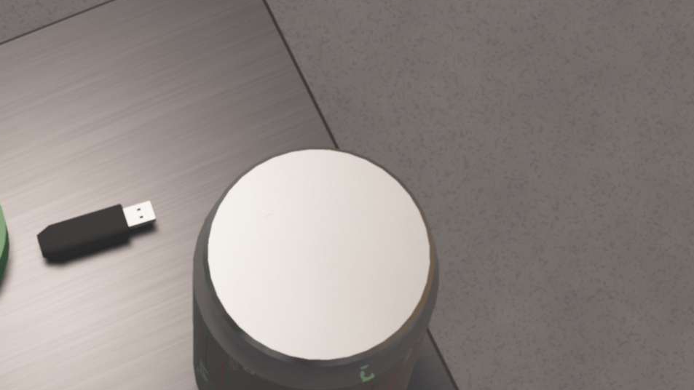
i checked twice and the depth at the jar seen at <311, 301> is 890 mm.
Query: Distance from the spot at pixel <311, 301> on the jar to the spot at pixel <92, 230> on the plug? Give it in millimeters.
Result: 194 mm.
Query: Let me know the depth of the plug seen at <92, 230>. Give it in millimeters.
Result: 1050 mm.
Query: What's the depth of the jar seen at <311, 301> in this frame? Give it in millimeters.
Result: 890 mm.
